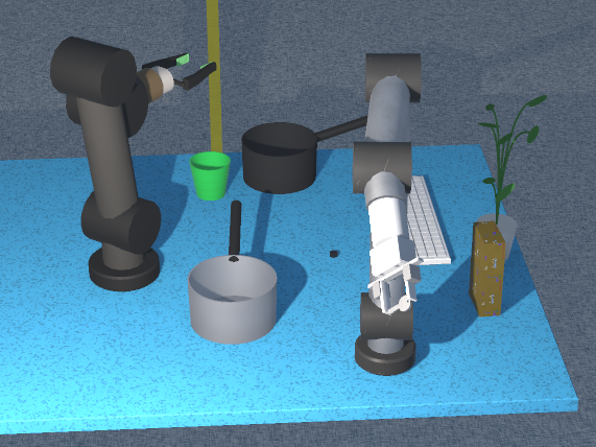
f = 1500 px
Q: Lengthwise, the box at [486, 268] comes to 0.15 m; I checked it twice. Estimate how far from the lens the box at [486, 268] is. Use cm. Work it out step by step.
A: True size = 15.0 cm (from the question)
Edges: (484, 316), (490, 222)
Size in pixels = sqrt((490 - 484)^2 + (316 - 222)^2) = 94 px
Depth = focal length * true size / size in pixels = 1500 * 15.0 / 94 = 239.4 cm
